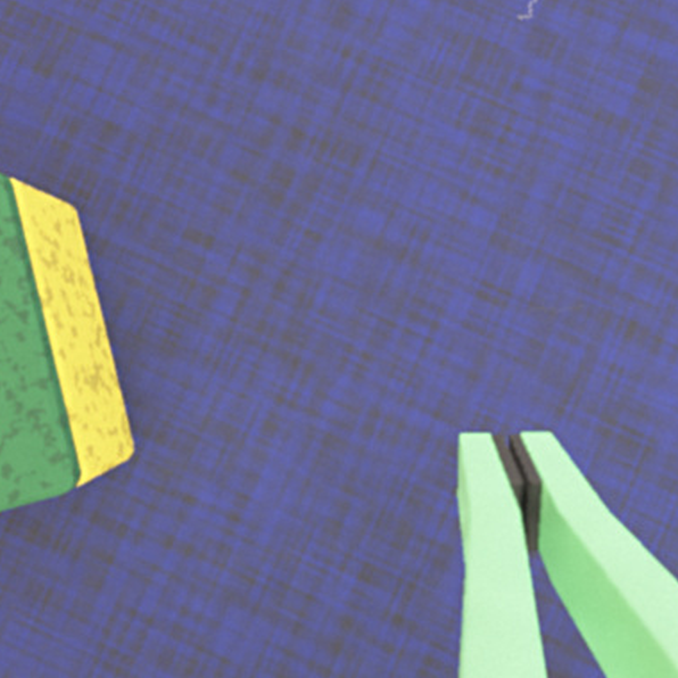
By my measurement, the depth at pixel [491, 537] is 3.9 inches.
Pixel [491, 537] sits 3.9 inches from the camera.
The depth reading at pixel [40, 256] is 5.5 inches.
